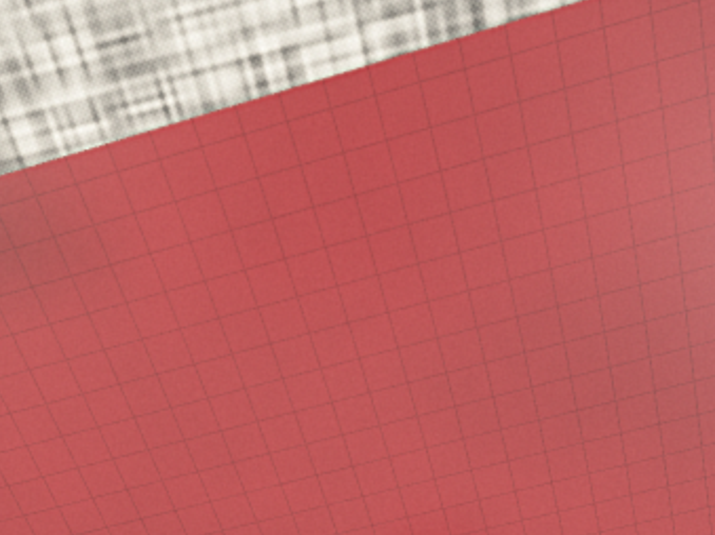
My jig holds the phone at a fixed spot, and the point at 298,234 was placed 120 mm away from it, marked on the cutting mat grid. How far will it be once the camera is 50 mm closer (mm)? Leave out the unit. 70
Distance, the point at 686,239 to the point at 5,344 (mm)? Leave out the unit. 107
